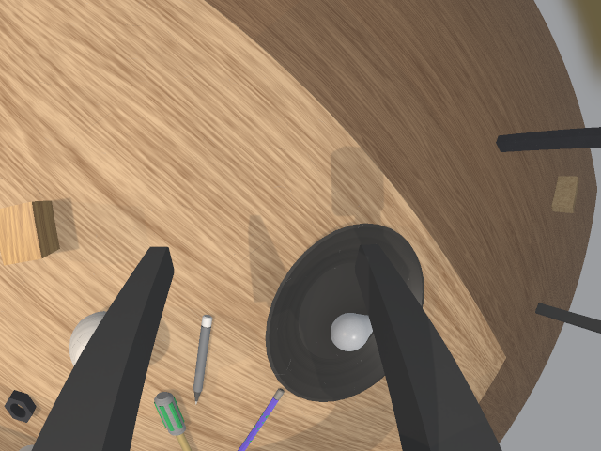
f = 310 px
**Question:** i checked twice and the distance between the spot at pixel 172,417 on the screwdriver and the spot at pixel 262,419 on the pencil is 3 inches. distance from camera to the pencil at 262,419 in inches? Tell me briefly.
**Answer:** The camera is 8.5 inches from the pencil at 262,419.

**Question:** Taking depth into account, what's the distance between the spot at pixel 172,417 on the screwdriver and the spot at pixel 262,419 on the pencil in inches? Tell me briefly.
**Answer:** It comes to 3 inches.

